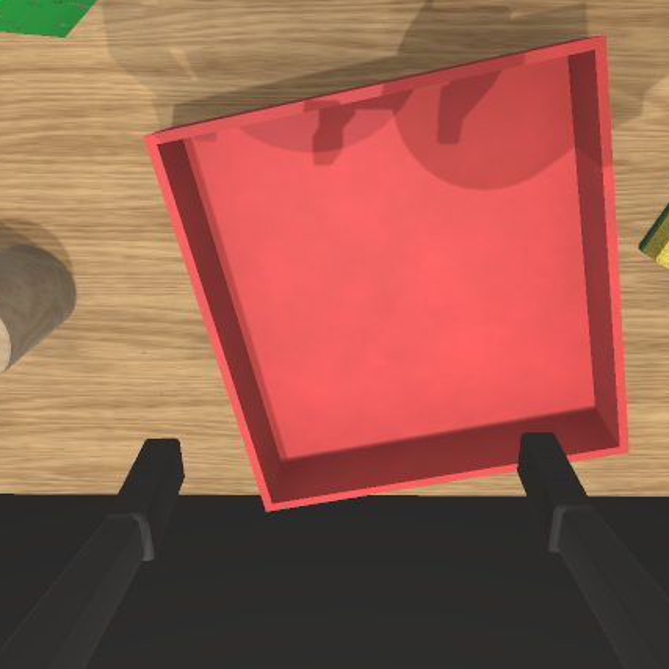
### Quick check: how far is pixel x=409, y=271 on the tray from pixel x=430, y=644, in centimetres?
55.2

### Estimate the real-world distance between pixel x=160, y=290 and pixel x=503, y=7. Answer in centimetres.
23.9

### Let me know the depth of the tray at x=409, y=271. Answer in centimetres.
34.6

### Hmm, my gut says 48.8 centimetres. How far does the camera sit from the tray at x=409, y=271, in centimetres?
34.6

